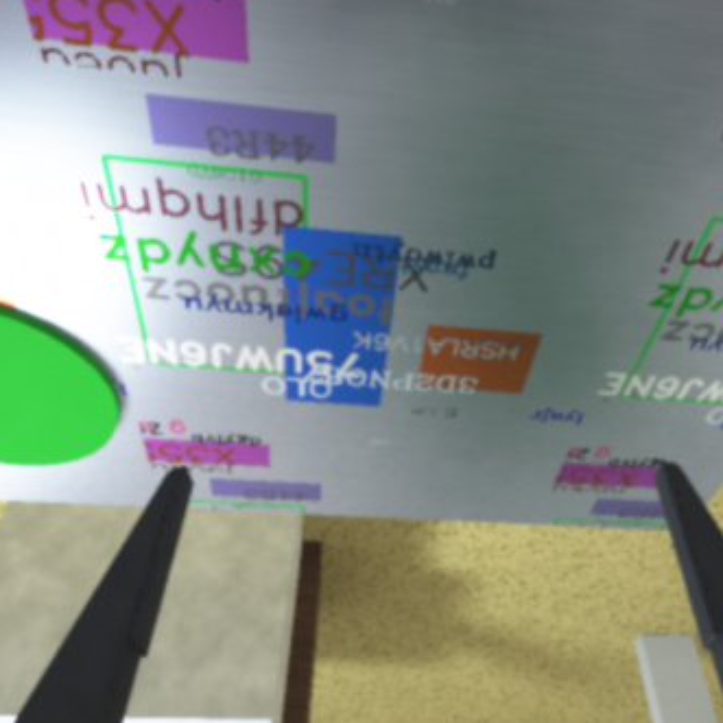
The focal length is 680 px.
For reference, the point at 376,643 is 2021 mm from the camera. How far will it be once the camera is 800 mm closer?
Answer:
1221 mm
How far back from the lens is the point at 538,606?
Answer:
1815 mm
